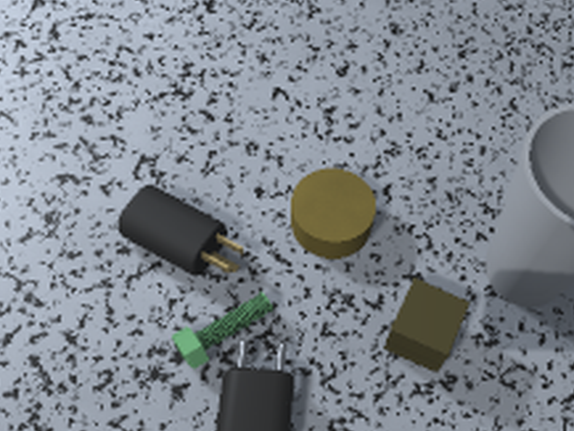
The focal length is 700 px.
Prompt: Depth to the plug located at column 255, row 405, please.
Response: 33.3 centimetres

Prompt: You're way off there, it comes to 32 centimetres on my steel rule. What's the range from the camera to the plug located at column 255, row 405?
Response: 32 centimetres

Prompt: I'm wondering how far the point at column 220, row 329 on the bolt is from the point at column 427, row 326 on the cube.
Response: 10 centimetres

